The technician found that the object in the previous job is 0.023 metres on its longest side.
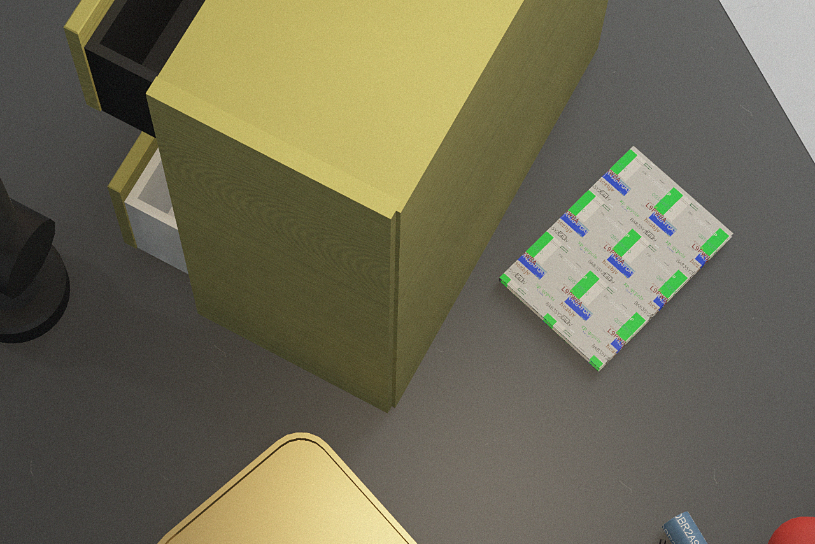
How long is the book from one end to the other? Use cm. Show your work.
Depth ≈ 203.5 cm
Edge pixels: (548, 325), (682, 189)
Size in pixels = √((682 − 548)² + (325 − 189)²) = 191 px
Focal length ≈ 2290 px
Actual size = depth × size in pixels ÷ focal length = 203.5 × 191 ÷ 2290 = 17.0 cm
